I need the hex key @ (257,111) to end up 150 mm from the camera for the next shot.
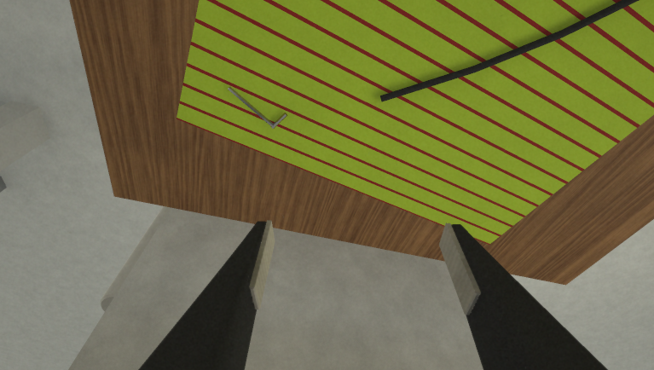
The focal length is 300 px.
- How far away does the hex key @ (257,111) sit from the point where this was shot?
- 275 mm
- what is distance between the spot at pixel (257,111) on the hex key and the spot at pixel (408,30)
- 146 mm
